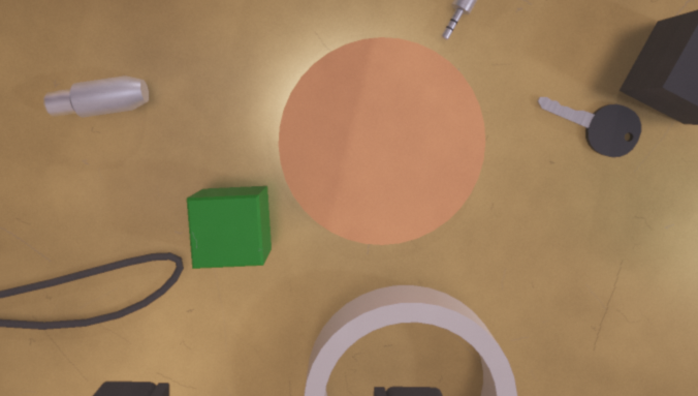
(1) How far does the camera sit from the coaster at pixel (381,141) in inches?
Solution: 9.8 inches.
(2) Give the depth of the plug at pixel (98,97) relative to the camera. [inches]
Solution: 9.1 inches.
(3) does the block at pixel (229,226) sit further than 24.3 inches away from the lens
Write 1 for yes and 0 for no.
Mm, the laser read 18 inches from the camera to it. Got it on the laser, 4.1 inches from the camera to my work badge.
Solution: 0.
